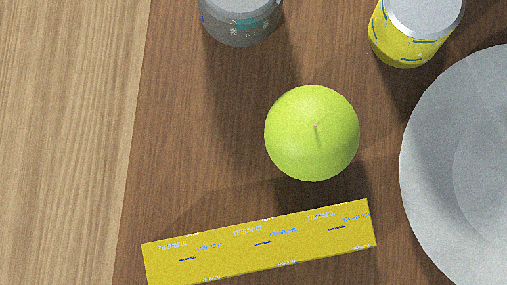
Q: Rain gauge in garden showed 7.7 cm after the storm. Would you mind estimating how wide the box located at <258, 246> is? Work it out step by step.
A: Distance ≈ 87.0 cm
Edges: (253, 221), (263, 269)
Size in pixels = √((263 − 253)² + (269 − 221)²) = 49 px
Focal length ≈ 1060 px
Physical size = distance × size in pixels / focal length = 87.0 × 49 / 1060 = 4.0 cm
